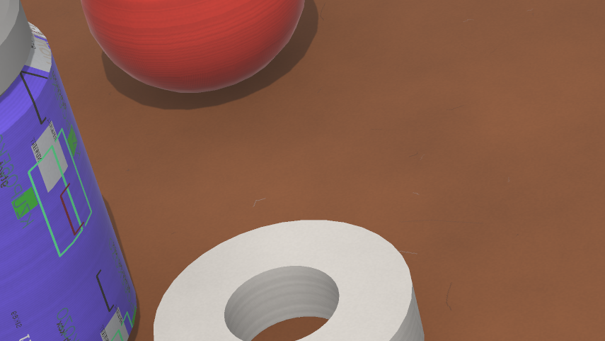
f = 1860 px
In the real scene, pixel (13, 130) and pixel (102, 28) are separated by 13.9 centimetres, point to point.
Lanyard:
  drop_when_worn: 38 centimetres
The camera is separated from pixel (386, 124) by 59.3 centimetres.
